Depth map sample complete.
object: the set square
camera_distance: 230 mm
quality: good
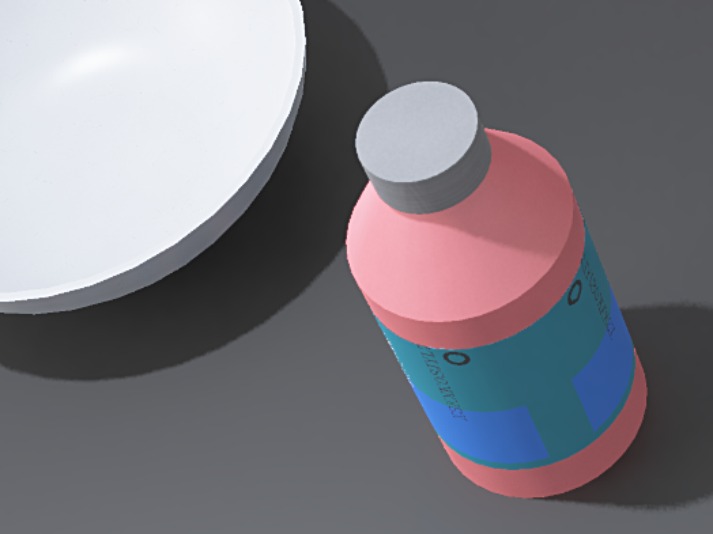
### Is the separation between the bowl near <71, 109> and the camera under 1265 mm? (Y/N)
Y.

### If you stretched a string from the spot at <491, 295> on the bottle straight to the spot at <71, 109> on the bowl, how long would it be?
240 mm.

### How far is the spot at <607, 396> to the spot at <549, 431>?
19 mm.

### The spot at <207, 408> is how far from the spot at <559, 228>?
154 mm.

